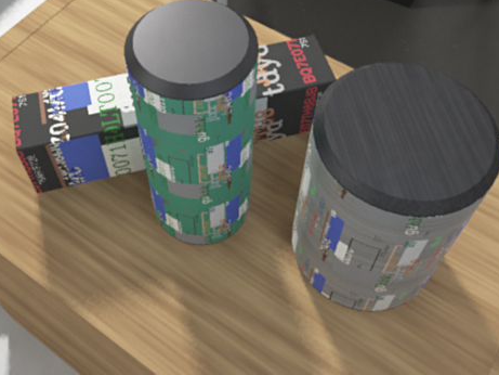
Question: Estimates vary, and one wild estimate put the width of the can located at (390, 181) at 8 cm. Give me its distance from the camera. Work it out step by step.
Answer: Real span: about 7.2 cm
Edges: (311, 134), (458, 235)
Span in the image = sqrt((458 - 311)^2 + (235 - 134)^2) = 178 px
Focal length: about 620 px
Depth = focal length * real span / span in the image = 620 * 7.2 / 178 = 25.1 cm
